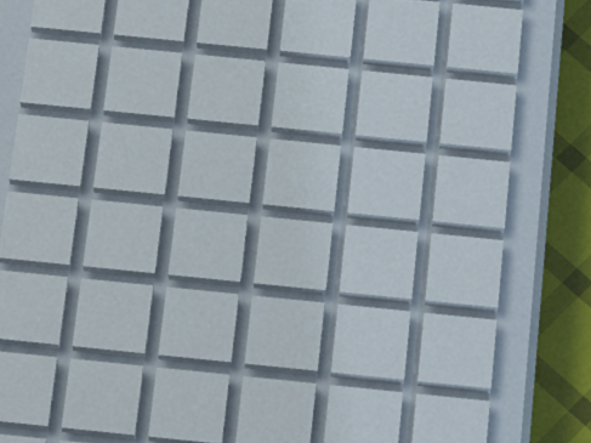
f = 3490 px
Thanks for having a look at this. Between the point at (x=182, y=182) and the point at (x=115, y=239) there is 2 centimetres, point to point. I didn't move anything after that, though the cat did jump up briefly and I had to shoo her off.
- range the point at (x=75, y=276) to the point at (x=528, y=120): 11 centimetres
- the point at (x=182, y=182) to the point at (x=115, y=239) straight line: 2 centimetres
